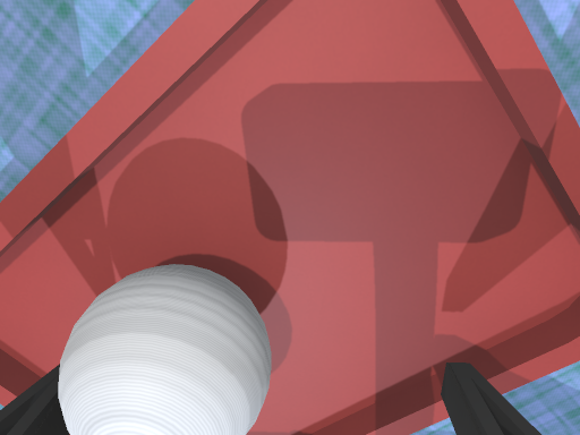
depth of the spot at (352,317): 0.105 metres
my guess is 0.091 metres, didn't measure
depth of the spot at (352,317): 0.105 metres
